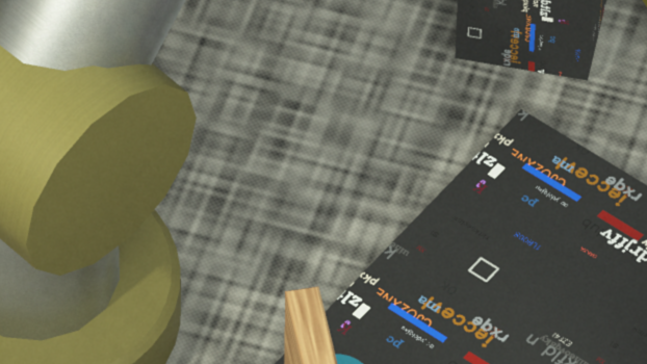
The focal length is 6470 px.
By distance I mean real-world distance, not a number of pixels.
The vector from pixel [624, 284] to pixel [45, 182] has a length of 32 cm.
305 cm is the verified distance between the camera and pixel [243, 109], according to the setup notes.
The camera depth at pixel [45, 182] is 279 cm.
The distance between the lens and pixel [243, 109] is 305 cm.
